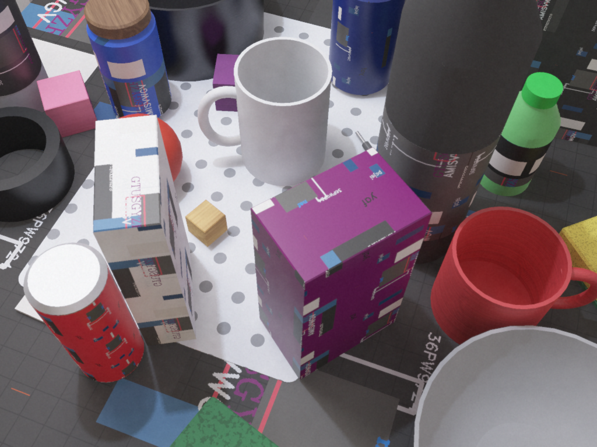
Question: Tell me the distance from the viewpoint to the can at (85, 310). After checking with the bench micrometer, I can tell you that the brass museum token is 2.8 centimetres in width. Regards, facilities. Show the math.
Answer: True span ≈ 5.2 cm
Opposite edges: (56, 336), (118, 288)
Apparent span = √((118 - 56)² + (336 - 288)²) = 78 px
Focal length ≈ 630 px
Depth = focal length × true span / apparent span = 630 × 5.2 / 78 = 42.0 cm
